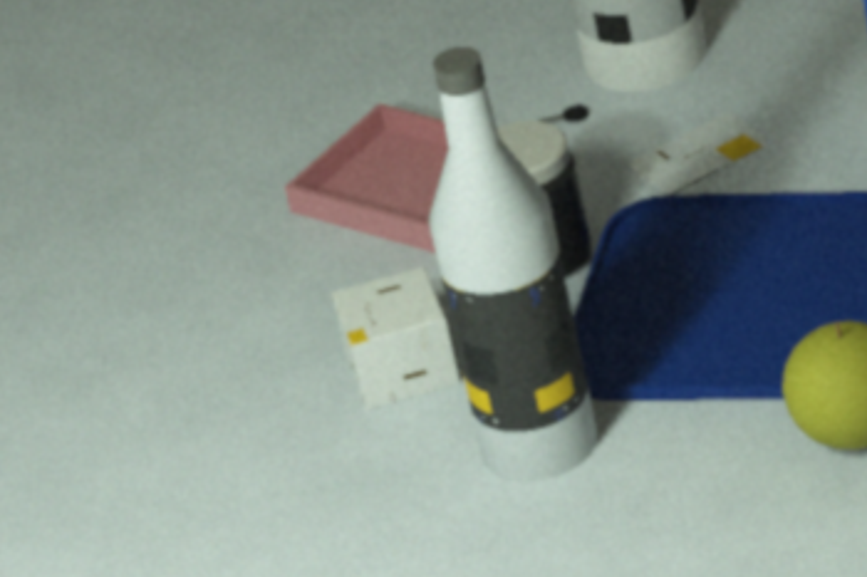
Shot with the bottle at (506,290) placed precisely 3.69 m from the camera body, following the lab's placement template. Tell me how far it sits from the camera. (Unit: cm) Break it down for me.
Depth ≈ 369.0 cm (given)
No estimate is needed, so the answer is 369.0 cm.
